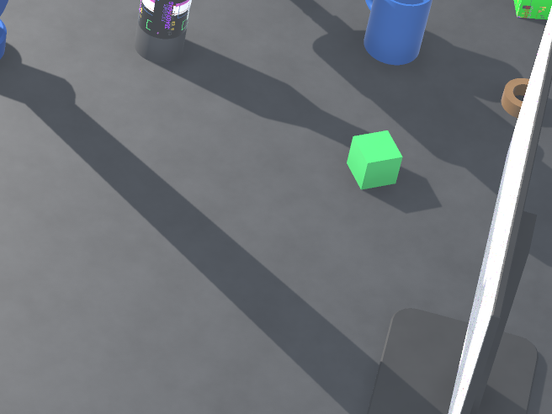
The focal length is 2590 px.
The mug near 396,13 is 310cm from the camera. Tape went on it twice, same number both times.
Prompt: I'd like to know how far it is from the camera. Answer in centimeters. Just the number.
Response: 310

